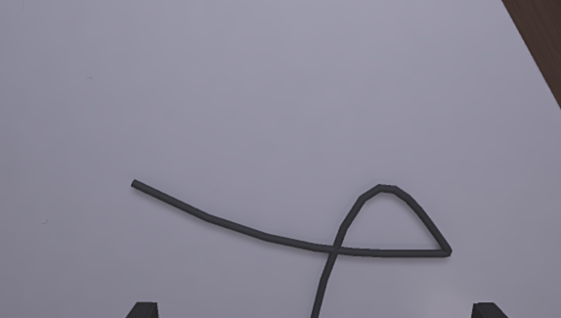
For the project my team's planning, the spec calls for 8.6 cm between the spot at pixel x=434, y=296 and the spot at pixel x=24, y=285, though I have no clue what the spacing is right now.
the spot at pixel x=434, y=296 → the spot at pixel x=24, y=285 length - 29.8 cm
